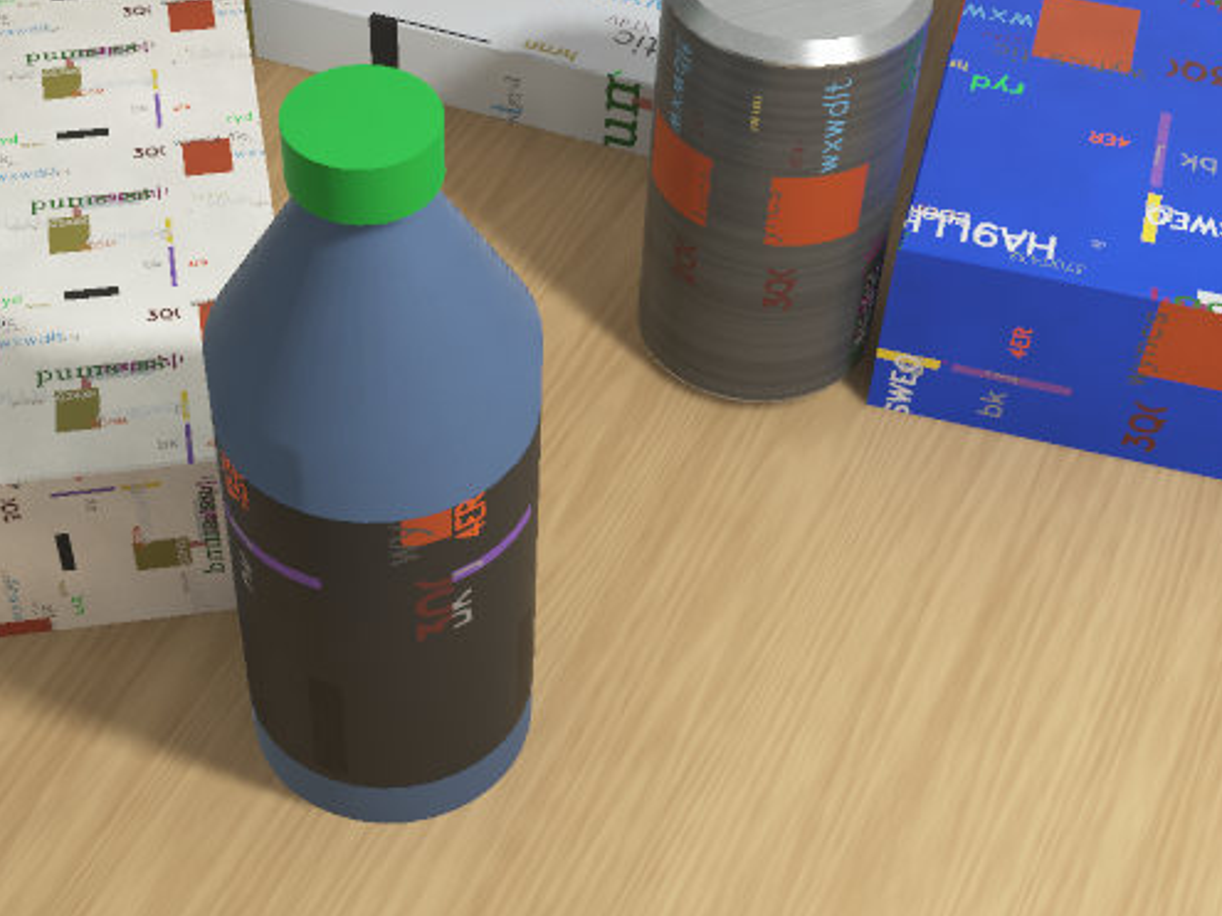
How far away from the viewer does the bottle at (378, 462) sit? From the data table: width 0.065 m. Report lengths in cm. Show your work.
True span ~ 6.5 cm (your figure)
Edge pixels: (216, 444), (539, 444)
Span in the image = 539 - 216 = 323 px
Focal length ~ 2160 px
Depth = focal length * true span / span in the image = 2160 * 6.5 / 323 = 43.5 cm
